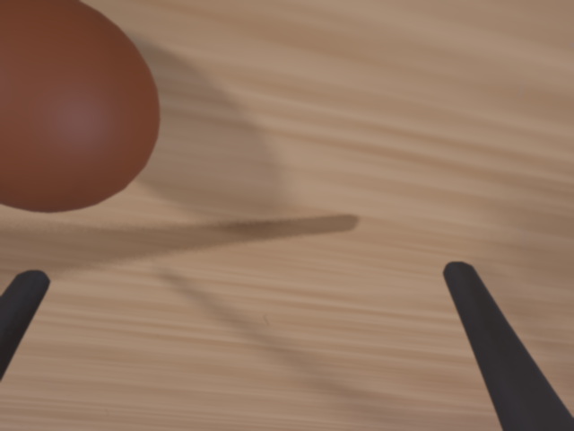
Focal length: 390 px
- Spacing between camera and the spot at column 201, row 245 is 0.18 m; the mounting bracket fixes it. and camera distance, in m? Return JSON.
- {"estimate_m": 0.18}
